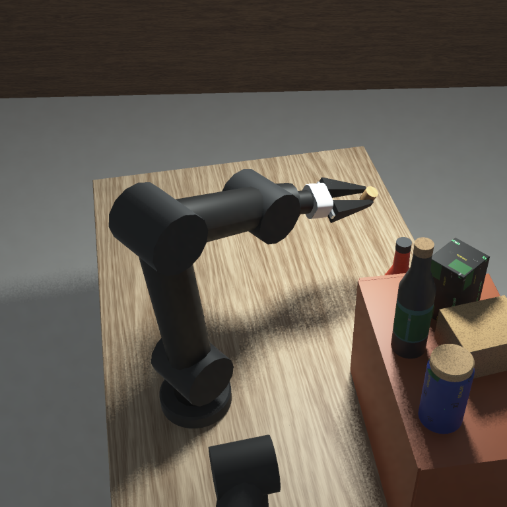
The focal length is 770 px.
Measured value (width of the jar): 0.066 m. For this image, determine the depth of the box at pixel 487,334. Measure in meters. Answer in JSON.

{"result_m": 1.24}

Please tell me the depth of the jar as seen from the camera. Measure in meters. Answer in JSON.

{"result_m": 1.104}

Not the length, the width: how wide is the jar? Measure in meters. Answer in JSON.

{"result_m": 0.066}

